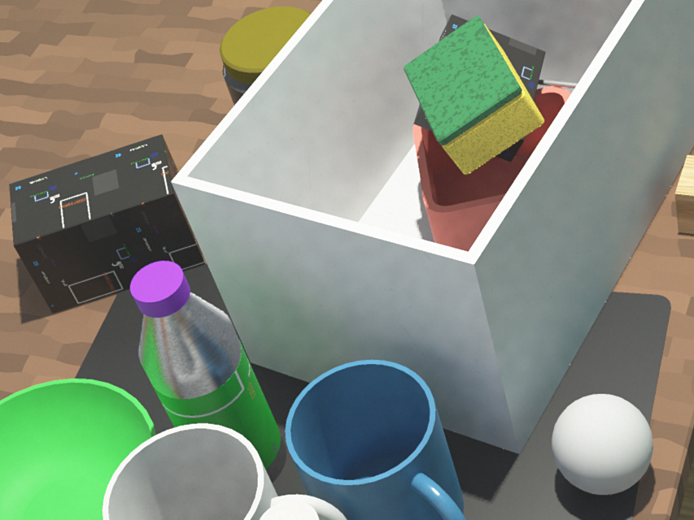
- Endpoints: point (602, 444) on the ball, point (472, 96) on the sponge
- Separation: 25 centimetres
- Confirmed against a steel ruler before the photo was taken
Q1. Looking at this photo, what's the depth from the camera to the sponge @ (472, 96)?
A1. approx. 95.4 centimetres

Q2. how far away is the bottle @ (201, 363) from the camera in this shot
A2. approx. 89 centimetres

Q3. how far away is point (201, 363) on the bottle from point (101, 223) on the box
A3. approx. 25.4 centimetres

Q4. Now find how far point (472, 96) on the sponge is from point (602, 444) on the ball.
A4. 25 centimetres

